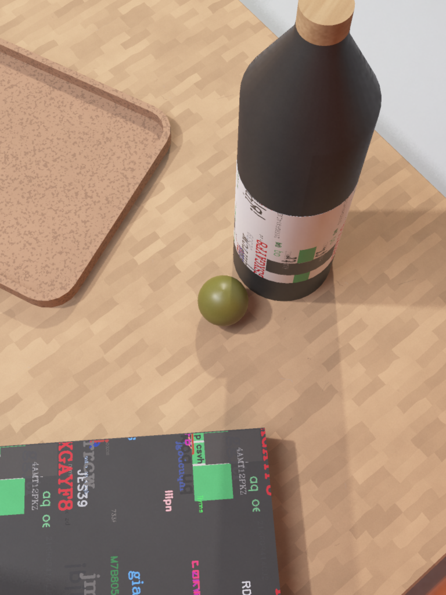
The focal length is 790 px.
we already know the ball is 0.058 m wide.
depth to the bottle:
0.658 m
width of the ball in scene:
0.058 m
